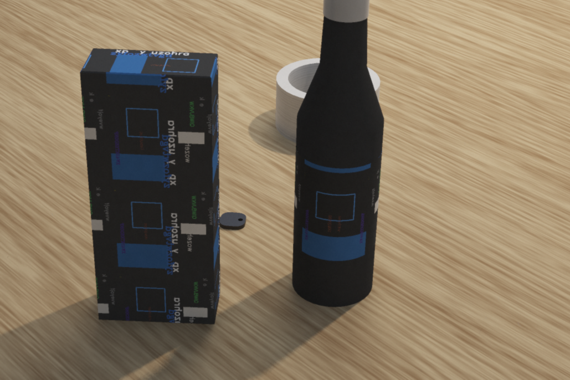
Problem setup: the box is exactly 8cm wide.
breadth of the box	8cm
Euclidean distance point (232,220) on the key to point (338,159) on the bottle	17cm
